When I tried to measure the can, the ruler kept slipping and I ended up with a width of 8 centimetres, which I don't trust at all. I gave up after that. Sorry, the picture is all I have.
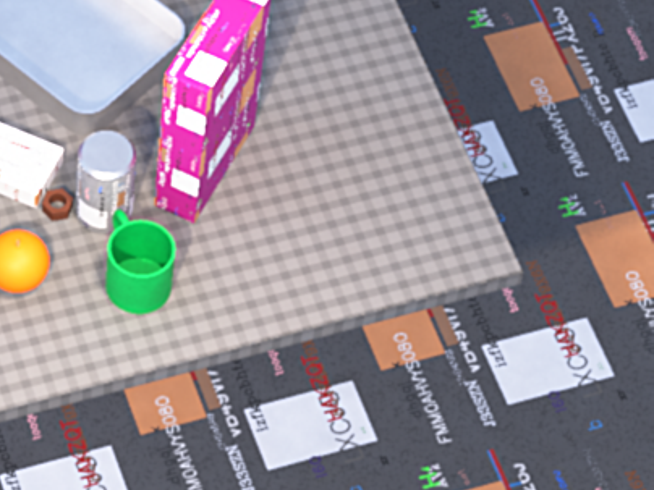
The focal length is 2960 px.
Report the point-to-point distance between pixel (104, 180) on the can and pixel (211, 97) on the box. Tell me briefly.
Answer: I get 17 centimetres.
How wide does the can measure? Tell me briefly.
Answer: Around 6 centimetres, I'd say.
